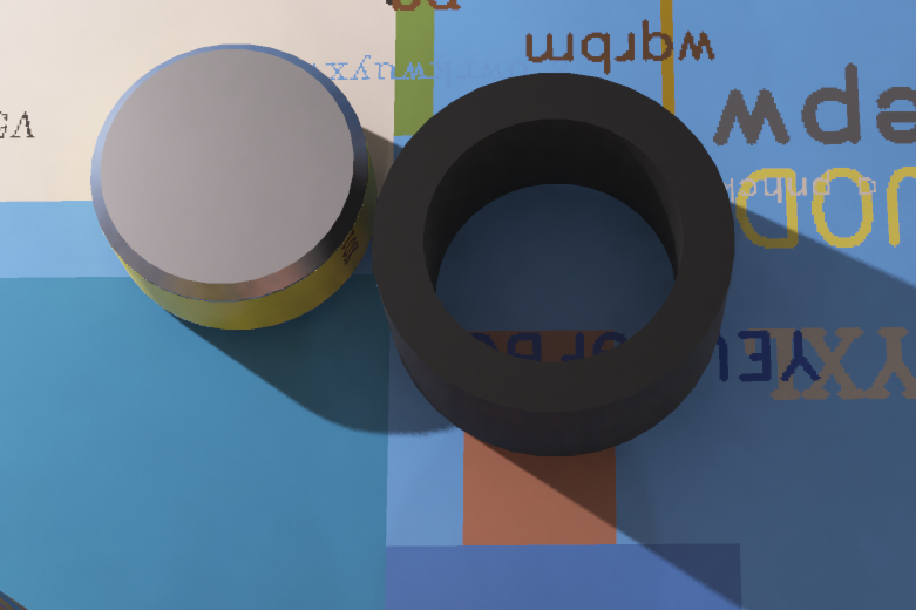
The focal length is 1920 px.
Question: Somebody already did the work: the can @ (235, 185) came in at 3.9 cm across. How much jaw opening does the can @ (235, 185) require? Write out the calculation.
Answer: Actual size ≈ 3.9 cm, as given
So the width is 3.9 cm.
